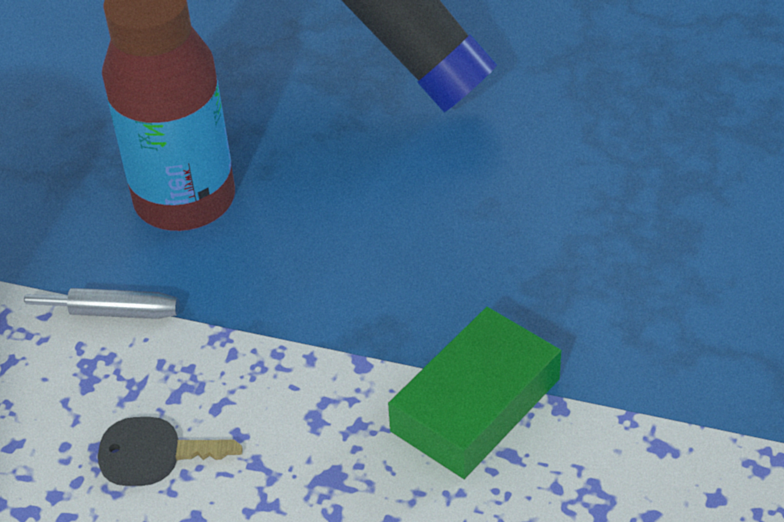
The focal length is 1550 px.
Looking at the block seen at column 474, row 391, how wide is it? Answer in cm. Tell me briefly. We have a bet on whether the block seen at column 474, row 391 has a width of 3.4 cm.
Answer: I'd estimate 3.8 cm.
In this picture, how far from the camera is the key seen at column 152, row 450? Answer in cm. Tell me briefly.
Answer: Estimated at 54.7 cm.
